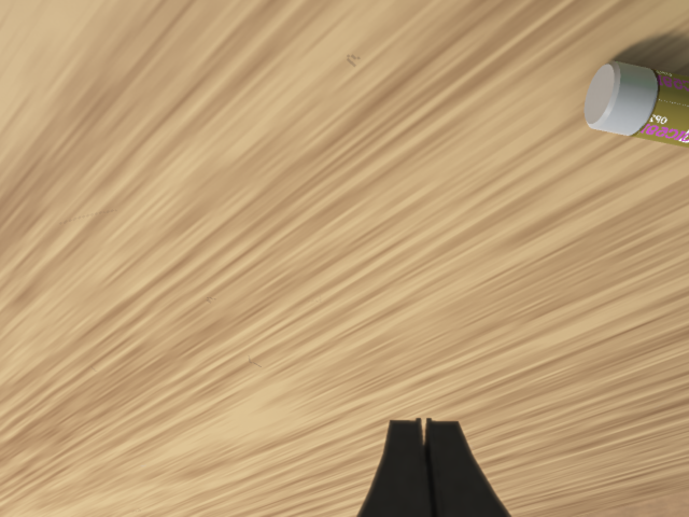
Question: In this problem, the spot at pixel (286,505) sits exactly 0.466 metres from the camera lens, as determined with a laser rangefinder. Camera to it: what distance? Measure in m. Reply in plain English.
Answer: The distance between the lens and the spot at pixel (286,505) is 0.466 meters.

